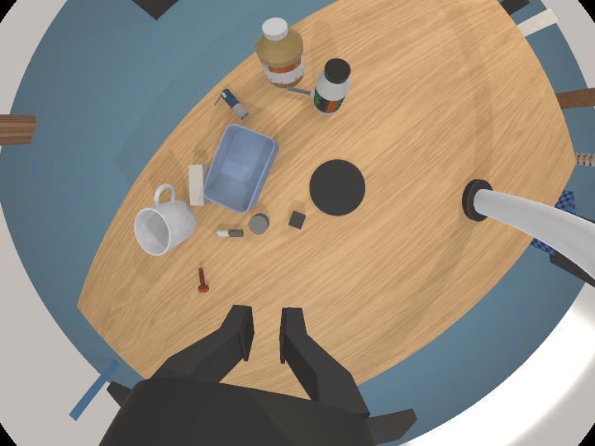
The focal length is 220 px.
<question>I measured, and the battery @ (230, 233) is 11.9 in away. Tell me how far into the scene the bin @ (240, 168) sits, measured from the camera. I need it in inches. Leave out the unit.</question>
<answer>11.4</answer>
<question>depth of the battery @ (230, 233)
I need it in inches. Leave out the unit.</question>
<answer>11.9</answer>
